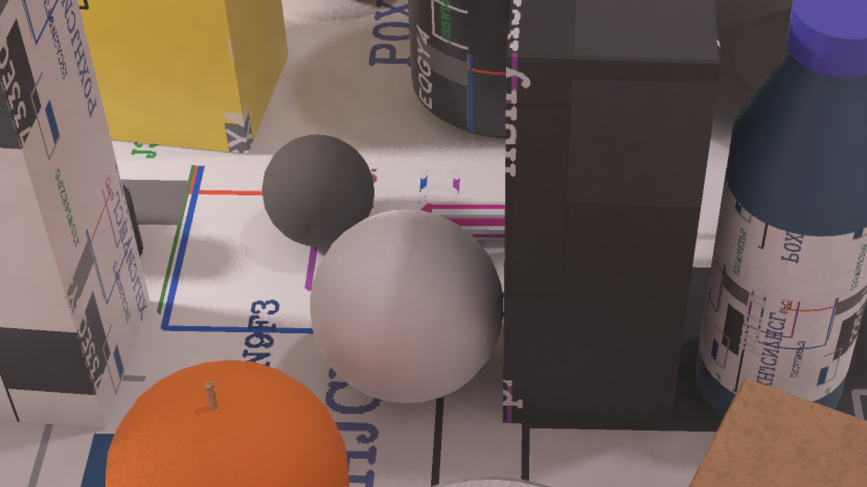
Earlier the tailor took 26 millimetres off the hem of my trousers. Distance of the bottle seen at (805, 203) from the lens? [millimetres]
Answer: about 448 millimetres
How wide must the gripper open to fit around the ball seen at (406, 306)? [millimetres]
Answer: about 64 millimetres
